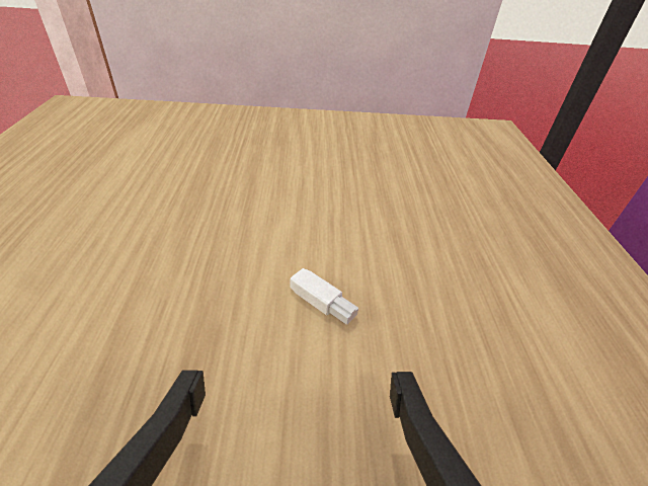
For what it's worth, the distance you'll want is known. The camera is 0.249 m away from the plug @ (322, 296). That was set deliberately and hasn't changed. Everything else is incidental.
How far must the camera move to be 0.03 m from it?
0.219 m
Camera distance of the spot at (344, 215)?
0.337 m
